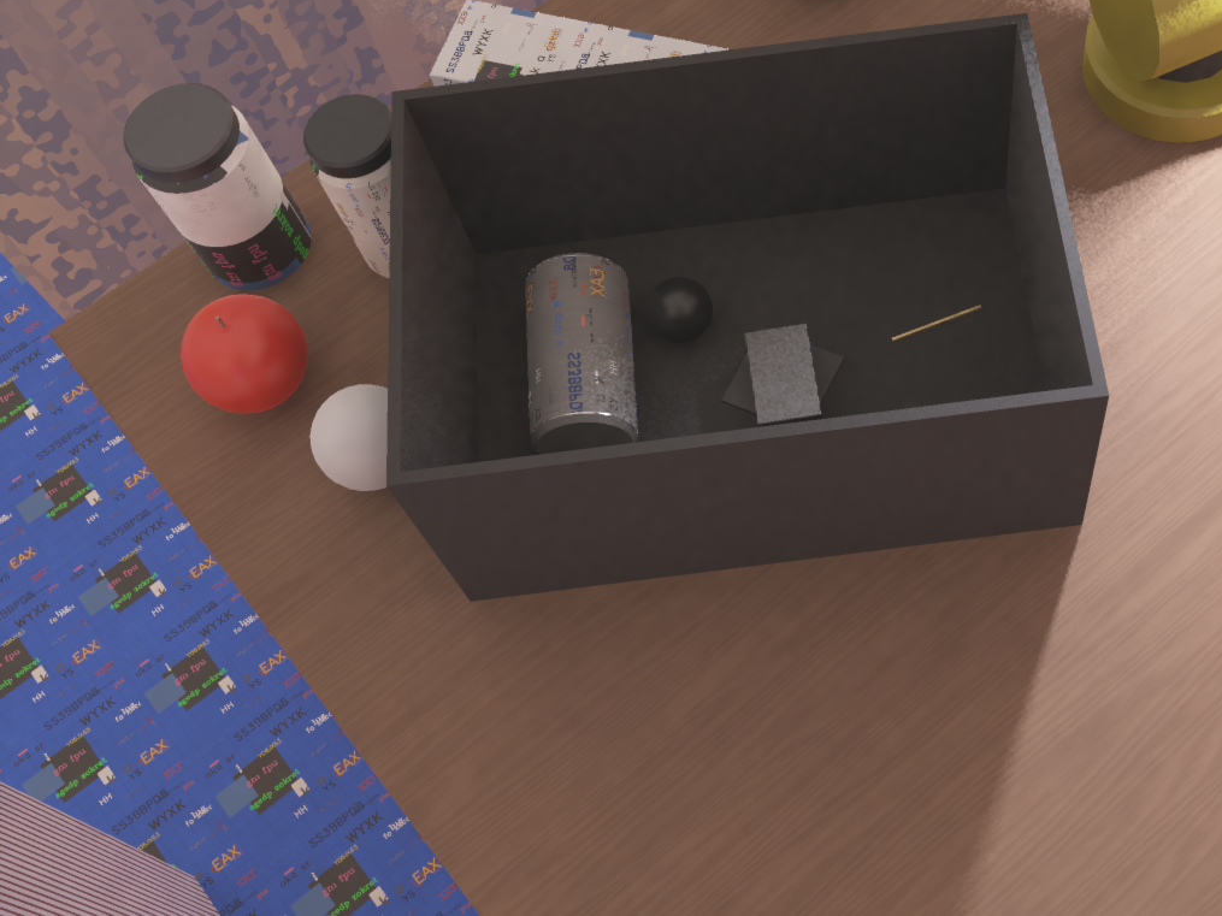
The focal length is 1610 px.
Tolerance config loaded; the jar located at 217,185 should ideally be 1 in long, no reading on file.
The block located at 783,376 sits 39.7 in from the camera.
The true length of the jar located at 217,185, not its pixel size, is 5.8 in.
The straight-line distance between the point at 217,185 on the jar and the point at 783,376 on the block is 14.5 in.
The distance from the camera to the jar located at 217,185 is 39.2 in.
